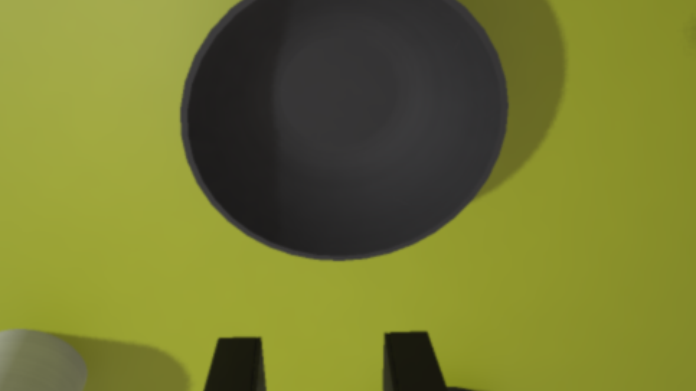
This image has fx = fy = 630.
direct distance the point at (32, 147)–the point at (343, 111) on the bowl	158 mm.
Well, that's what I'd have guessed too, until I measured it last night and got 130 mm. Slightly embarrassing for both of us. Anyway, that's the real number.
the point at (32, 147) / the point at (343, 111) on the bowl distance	130 mm.
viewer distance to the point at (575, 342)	343 mm.
